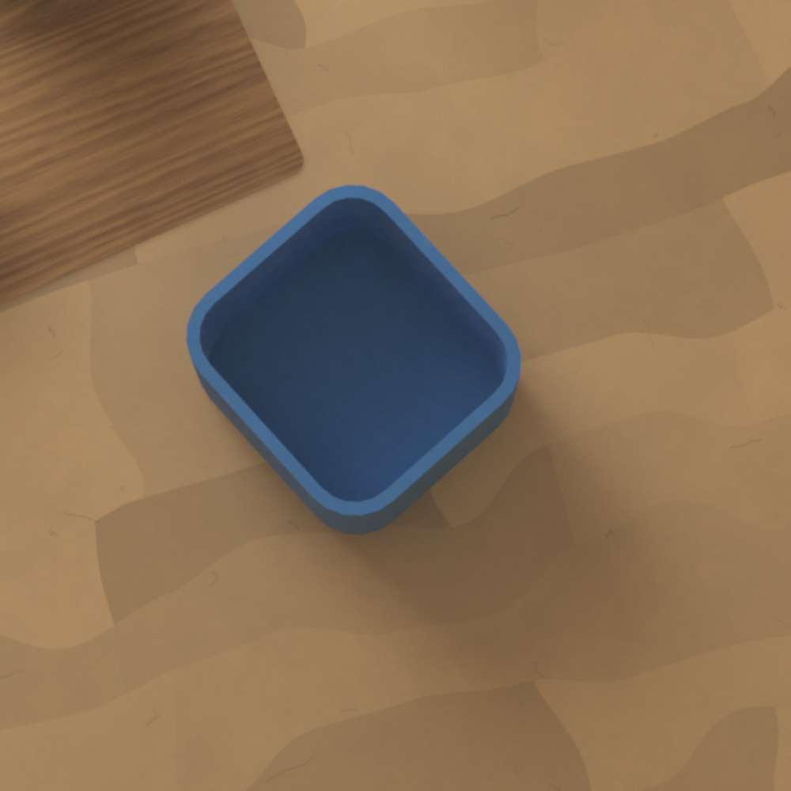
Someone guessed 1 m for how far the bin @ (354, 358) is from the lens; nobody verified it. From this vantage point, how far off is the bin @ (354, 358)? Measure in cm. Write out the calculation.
Real size ≈ 13.2 cm
Edge pixels: (254, 448), (454, 268)
Size in pixels = √((454 - 254)² + (448 - 268)²) = 269 px
Focal length ≈ 2850 px
Distance from the camera = focal length × real size / size in pixels = 2850 × 13.2 / 269 = 139.9 cm
